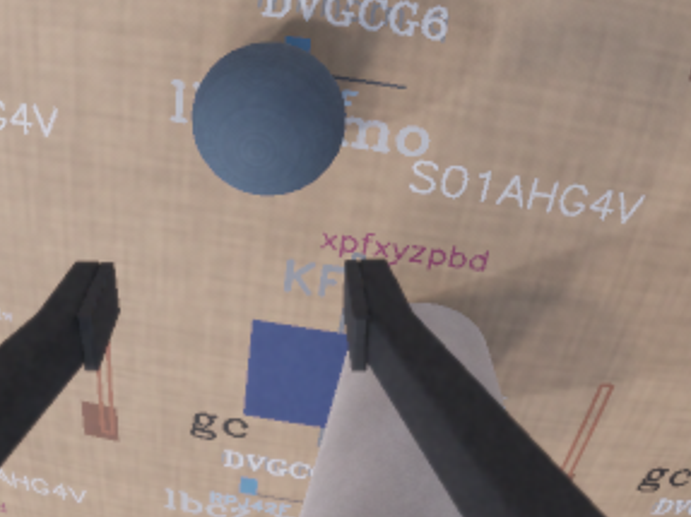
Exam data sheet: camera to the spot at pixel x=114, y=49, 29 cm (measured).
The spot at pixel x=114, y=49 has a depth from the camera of 29 cm.
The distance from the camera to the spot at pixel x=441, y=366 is 13 cm.
